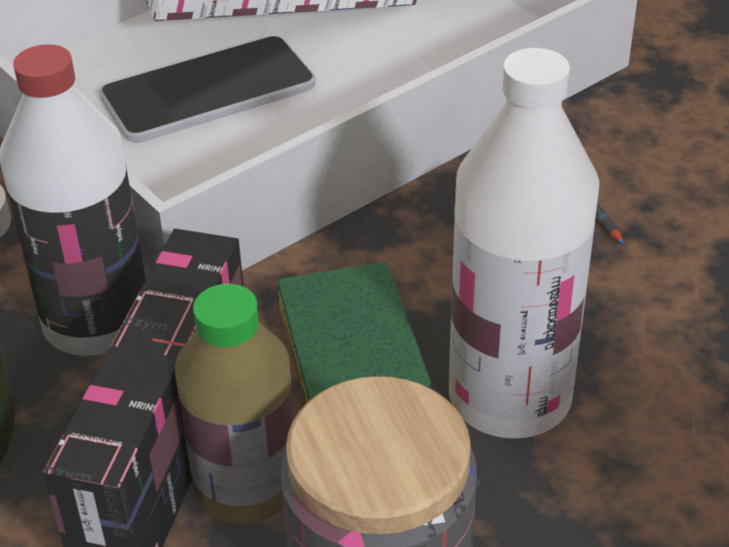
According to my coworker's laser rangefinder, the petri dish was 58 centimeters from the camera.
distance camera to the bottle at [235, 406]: 65 centimeters.
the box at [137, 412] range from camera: 66 centimeters.
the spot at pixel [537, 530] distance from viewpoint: 71 centimeters.
